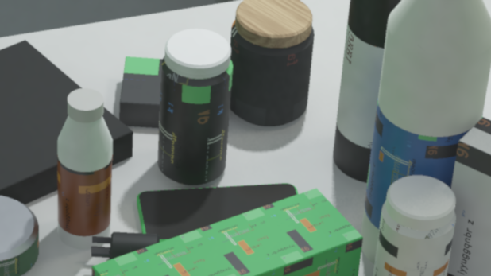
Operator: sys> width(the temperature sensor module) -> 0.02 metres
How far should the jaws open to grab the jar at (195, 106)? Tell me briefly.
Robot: Approximately 0.06 metres.
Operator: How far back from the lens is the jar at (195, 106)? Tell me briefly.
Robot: 1.8 metres from the camera.
